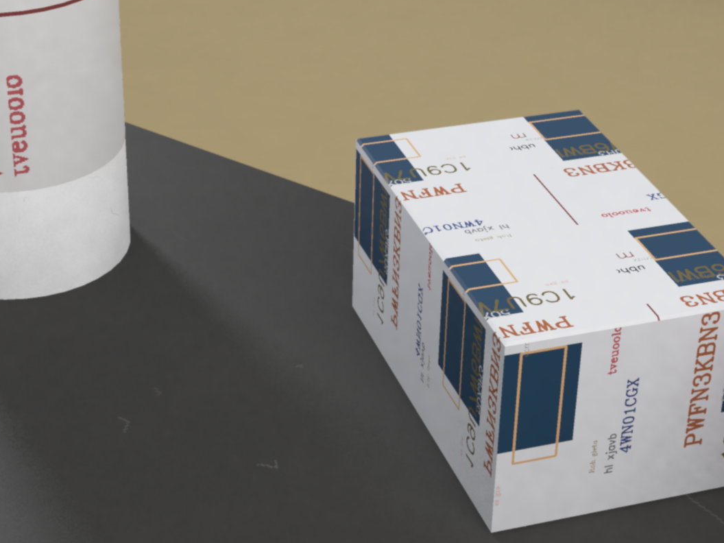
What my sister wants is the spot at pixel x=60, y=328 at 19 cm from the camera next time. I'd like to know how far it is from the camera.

58.1 cm

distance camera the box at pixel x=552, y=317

47.6 cm

